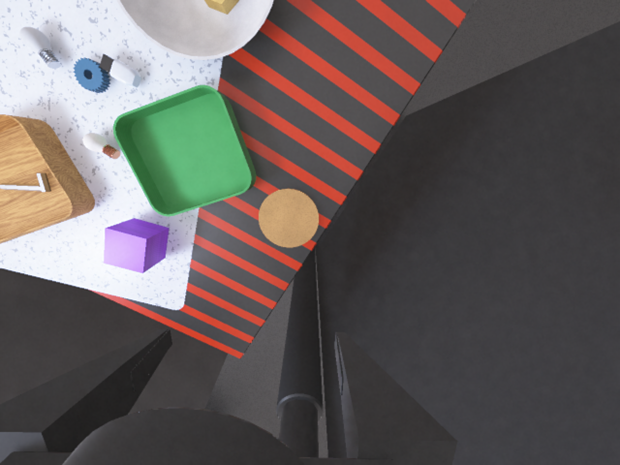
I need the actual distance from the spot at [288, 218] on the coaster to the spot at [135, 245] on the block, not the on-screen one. 20.6 cm
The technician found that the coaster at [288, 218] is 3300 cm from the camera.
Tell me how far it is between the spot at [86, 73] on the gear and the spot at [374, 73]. 35.7 cm
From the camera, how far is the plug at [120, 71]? 28.1 cm
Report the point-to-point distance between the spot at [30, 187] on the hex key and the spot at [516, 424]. 62.6 cm
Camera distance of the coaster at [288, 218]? About 34.9 cm, going by the photo. Is 3300 cm a typo?
